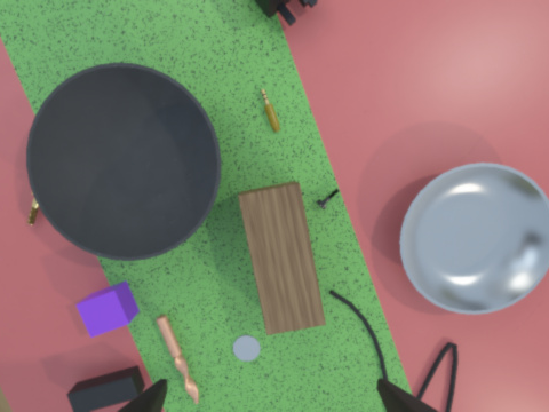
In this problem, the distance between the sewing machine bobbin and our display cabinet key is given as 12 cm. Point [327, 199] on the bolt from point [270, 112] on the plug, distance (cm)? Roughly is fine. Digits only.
9
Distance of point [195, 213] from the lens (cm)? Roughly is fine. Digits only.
28
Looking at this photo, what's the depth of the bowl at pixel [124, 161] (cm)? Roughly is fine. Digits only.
29
